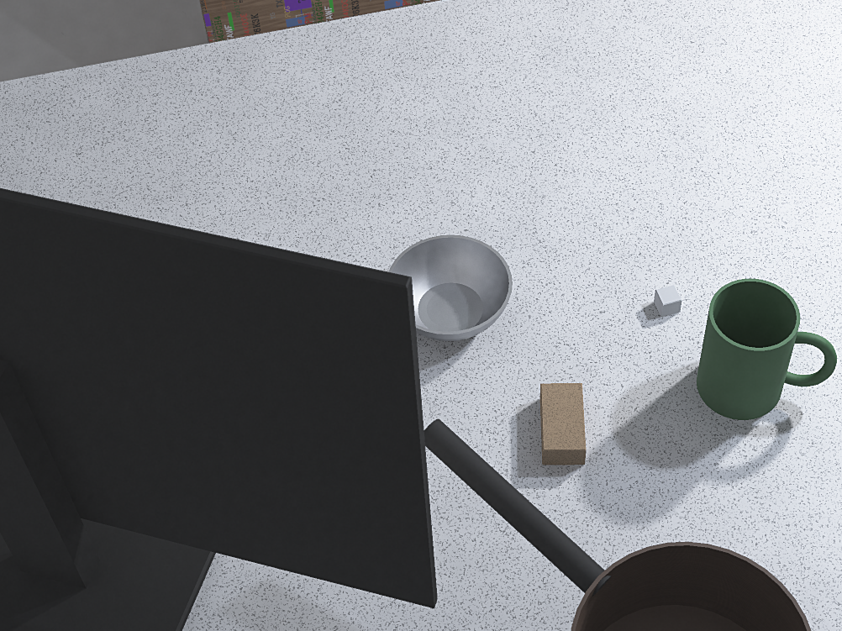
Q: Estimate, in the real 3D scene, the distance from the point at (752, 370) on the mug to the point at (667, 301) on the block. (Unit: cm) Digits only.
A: 13.6
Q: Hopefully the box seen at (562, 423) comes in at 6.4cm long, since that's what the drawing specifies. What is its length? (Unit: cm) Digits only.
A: 7
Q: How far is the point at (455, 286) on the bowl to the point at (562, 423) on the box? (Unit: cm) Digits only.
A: 18.4
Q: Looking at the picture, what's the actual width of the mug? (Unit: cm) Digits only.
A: 10
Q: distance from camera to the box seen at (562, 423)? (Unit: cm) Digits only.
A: 122.4
